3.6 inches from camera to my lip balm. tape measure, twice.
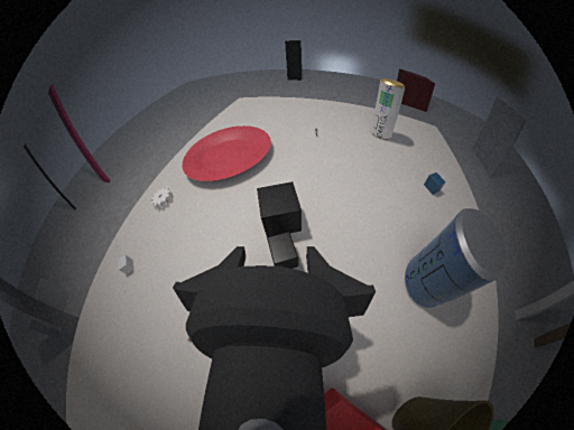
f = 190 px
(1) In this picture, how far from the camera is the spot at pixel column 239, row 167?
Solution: 12.2 inches
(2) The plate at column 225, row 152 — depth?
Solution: 13.9 inches
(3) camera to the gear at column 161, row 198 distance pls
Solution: 10.9 inches
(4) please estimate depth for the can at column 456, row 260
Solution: 4.2 inches
